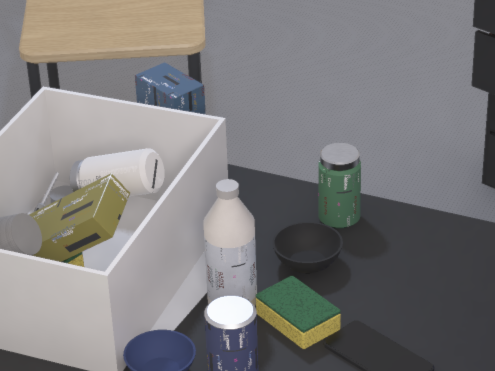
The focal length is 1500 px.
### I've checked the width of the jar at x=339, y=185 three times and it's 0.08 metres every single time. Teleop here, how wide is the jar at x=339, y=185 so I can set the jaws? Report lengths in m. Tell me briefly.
From what you told me, 0.08 metres.

